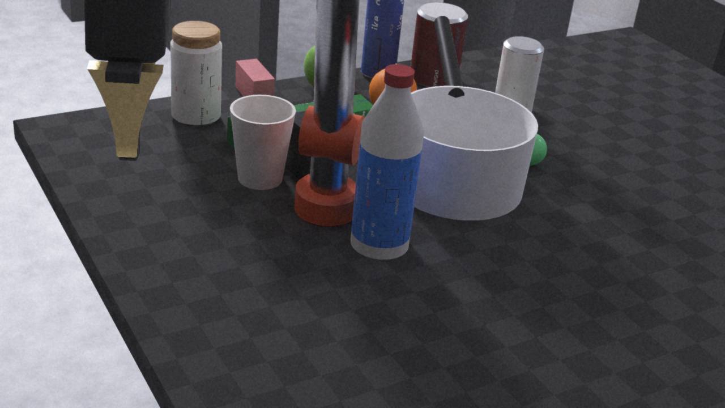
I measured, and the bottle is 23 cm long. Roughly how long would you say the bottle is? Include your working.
True span = 23.0 cm (your figure)
No estimate is needed, so the answer is 23.0 cm.
